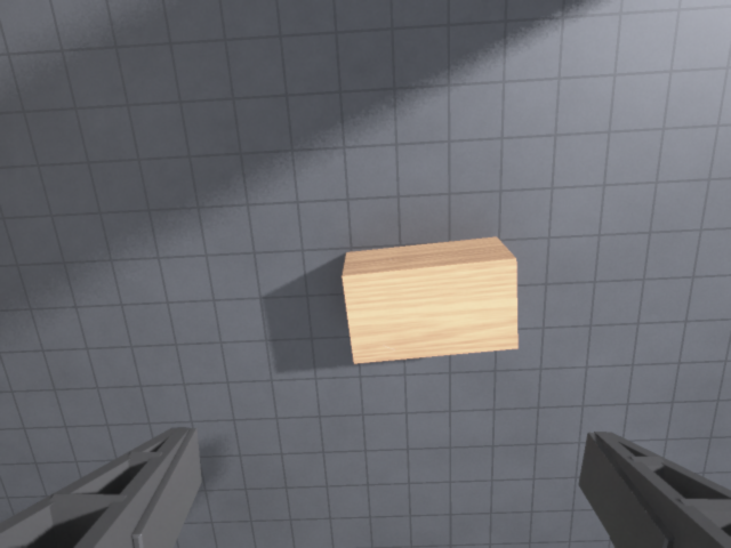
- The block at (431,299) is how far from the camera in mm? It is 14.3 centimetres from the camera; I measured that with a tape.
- 143 millimetres
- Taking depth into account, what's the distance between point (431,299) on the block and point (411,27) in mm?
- Around 78 millimetres
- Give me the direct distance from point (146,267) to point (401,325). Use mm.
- Around 88 millimetres
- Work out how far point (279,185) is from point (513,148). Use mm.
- Around 73 millimetres
